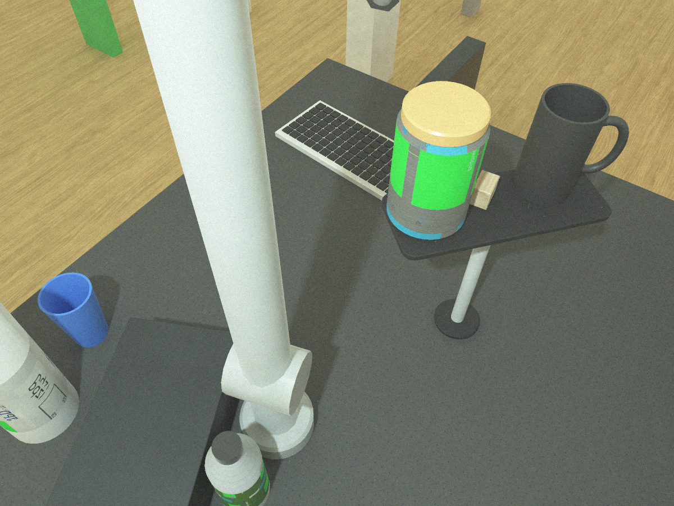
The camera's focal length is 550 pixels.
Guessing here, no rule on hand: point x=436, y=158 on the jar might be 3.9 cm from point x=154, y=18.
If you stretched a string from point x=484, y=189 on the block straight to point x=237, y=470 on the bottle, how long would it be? Estimated: 39.1 cm.
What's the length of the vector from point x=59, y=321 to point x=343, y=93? Roughly 71.3 cm.
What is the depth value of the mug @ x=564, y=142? 55.5 cm or so.
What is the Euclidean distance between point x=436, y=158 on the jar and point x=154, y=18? Estimated: 29.7 cm.
